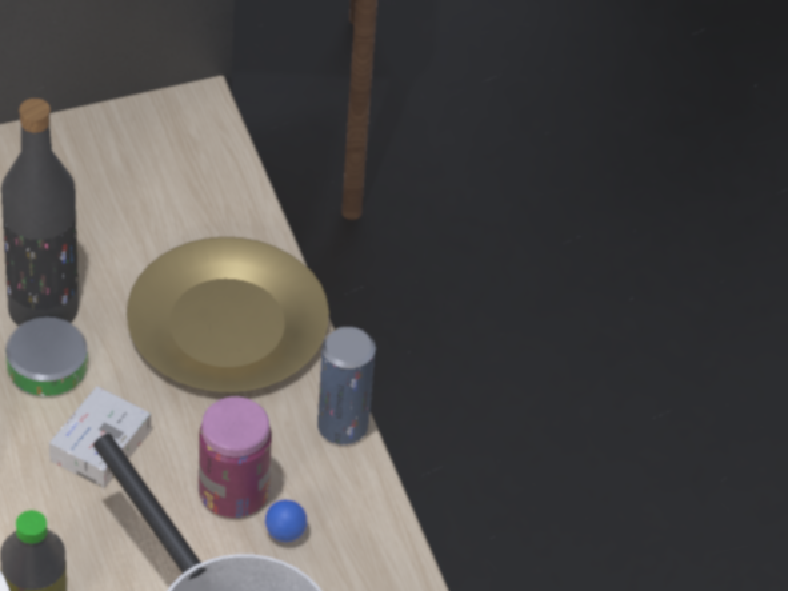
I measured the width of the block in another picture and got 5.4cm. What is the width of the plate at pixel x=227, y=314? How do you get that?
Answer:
Depth ≈ 342.9 cm
Opposite edges: (127, 314), (327, 314)
Span in pixels = 327 − 127 = 200 px
Focal length ≈ 3260 px
Actual span = depth × span in pixels / focal length = 342.9 × 200 / 3260 = 21.0 cm
